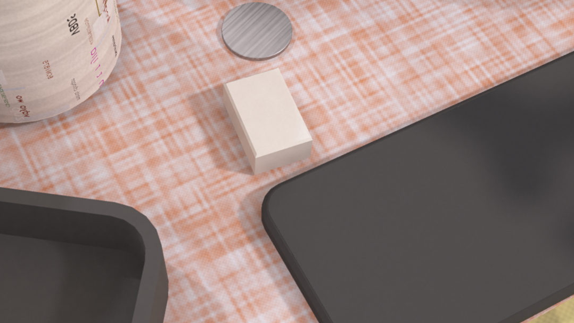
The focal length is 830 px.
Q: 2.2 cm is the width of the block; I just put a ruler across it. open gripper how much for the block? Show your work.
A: Actual span ≈ 2.2 cm, as given
Answer: 2.2 cm
